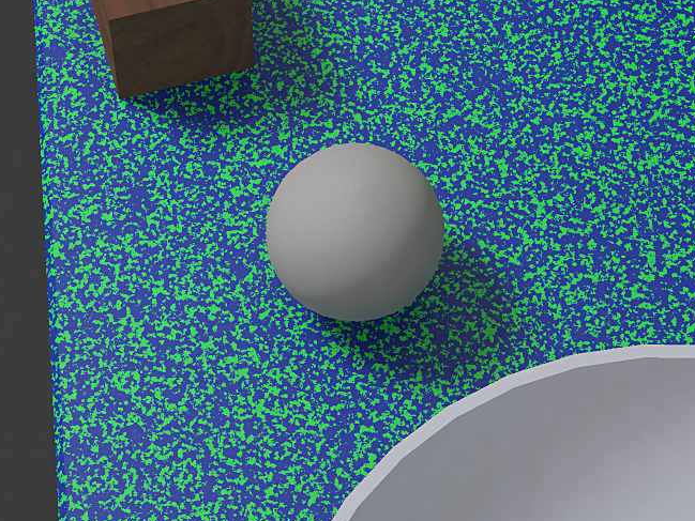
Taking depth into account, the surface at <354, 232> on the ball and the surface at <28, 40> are 89.7 centimeters apart.
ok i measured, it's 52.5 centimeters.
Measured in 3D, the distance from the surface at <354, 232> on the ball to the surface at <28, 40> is 52.5 centimeters.
